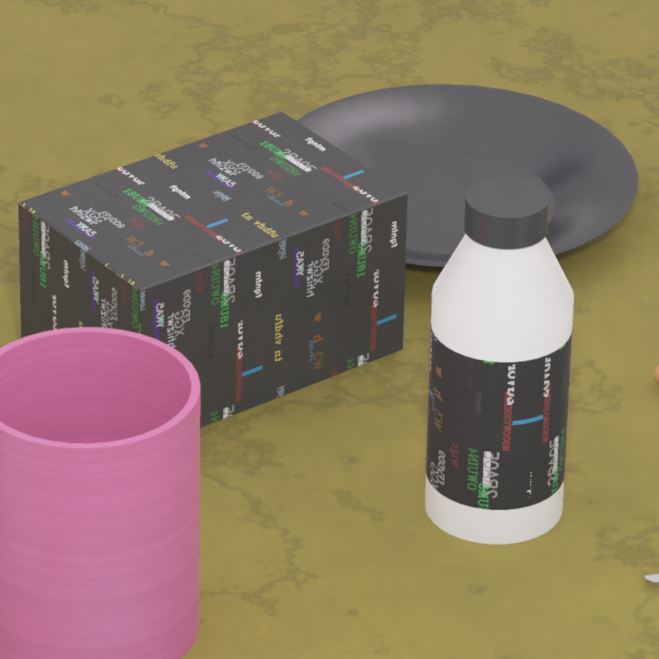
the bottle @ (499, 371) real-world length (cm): 14
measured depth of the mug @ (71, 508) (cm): 153
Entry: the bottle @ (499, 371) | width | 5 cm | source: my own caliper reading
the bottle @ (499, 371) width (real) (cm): 5
